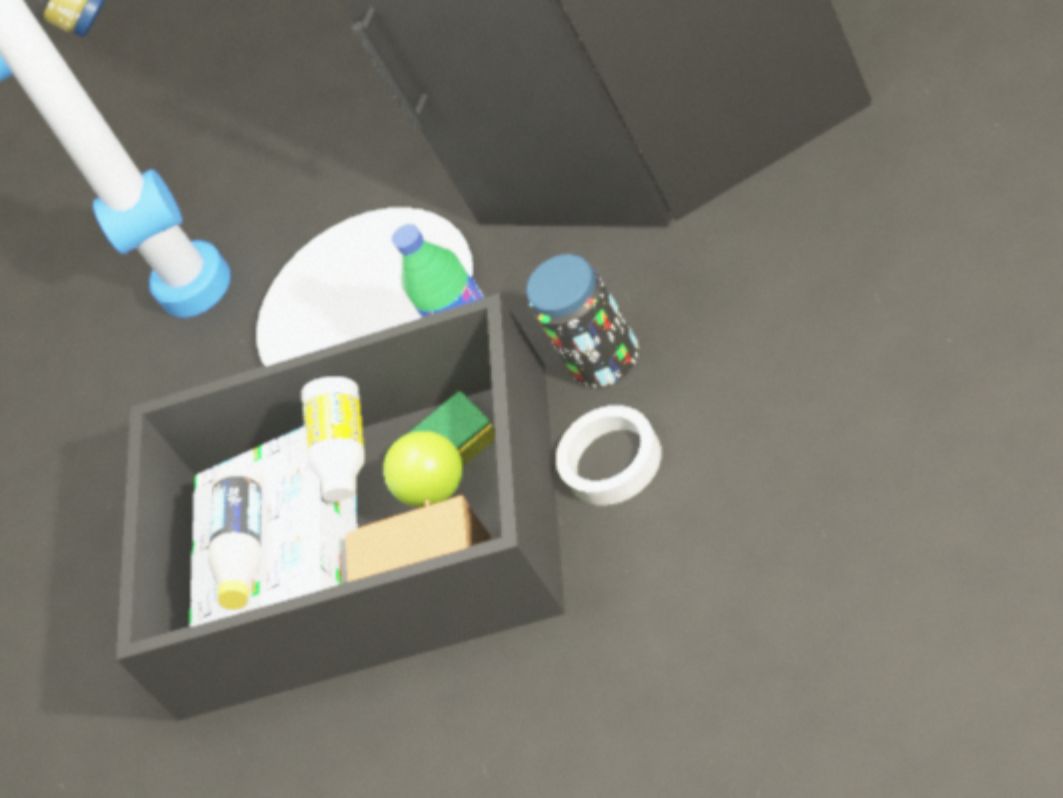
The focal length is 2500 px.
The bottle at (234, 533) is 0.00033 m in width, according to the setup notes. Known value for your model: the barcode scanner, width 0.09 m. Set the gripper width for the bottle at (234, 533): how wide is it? It looks closer to 0.05 m, so I'd double-check that 0.00033 m.
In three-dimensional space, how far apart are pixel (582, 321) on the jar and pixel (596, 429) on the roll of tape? 0.11 m
